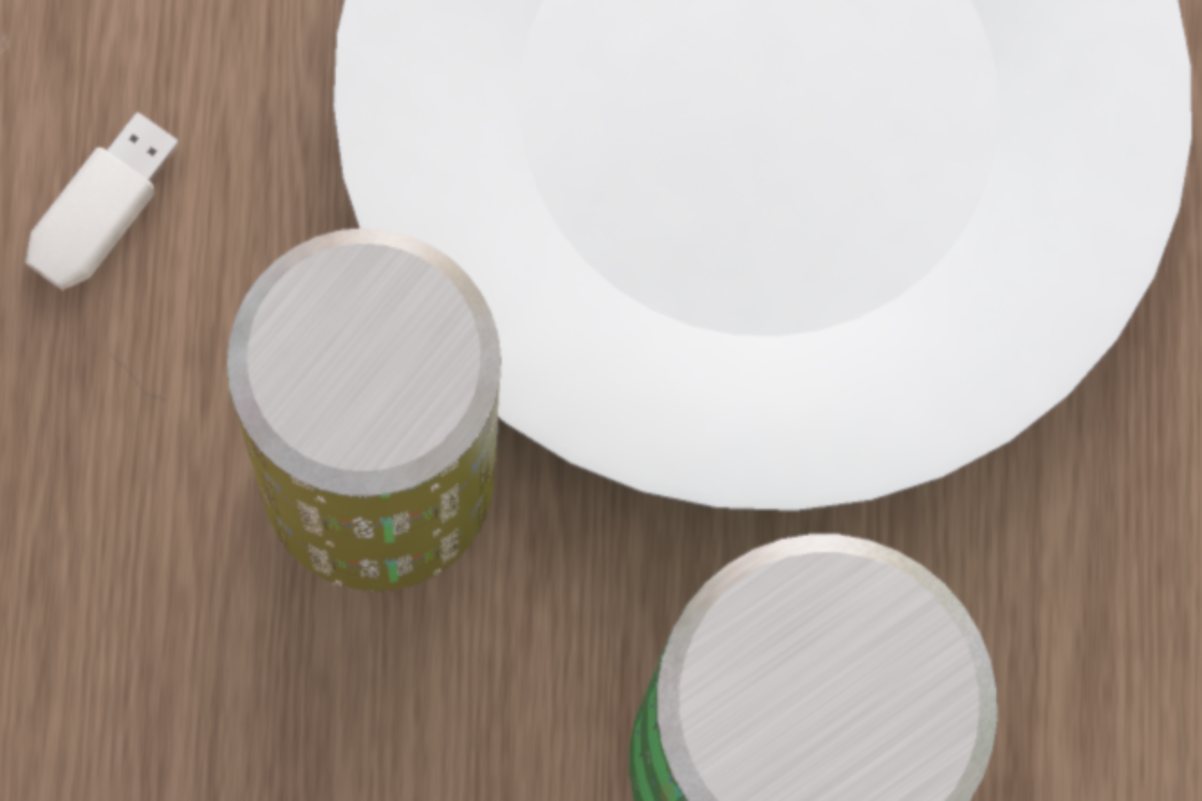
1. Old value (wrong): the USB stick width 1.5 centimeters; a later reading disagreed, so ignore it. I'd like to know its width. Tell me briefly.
The width of the USB stick is 1.7 centimeters.
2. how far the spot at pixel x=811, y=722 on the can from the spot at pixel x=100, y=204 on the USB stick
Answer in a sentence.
Measured in 3D, the distance from the spot at pixel x=811, y=722 on the can to the spot at pixel x=100, y=204 on the USB stick is 23 centimeters.
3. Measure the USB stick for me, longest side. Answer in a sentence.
The span of the USB stick along its longest direction is 4.4 centimeters.
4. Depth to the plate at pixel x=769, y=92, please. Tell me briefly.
The plate at pixel x=769, y=92 sits 84 centimeters from the camera.
